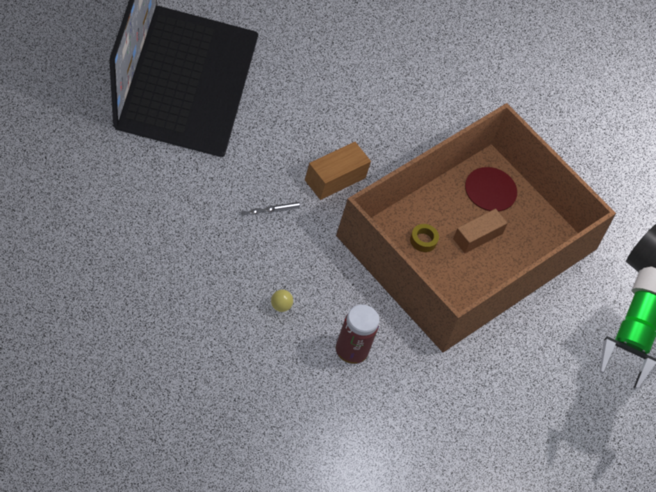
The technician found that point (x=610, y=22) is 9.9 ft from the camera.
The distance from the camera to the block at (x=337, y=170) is 8.9 ft.
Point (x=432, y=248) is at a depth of 8.9 ft.
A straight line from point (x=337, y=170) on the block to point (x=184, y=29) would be 1.1 ft long.
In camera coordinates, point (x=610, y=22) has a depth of 9.9 ft.
